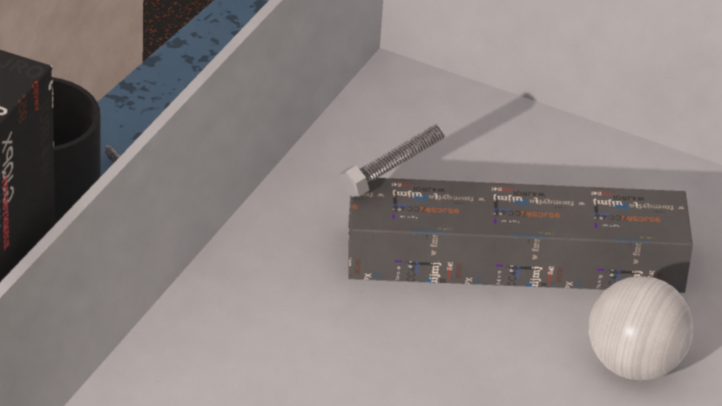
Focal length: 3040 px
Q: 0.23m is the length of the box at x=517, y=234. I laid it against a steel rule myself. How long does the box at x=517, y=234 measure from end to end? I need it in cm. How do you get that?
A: Actual size ≈ 23.0 cm (your figure)
So the length is 23.0 cm.
